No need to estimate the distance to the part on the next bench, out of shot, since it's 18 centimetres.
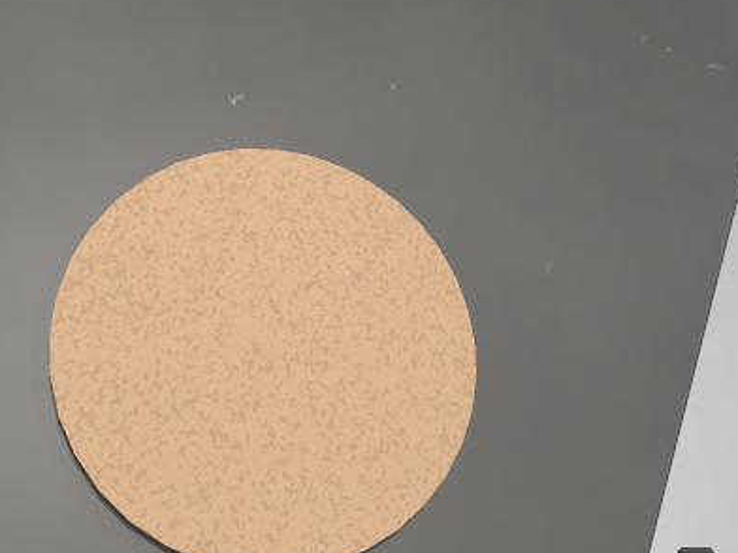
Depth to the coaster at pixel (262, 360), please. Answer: 18.6 centimetres
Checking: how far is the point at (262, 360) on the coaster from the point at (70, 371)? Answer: 4.2 centimetres
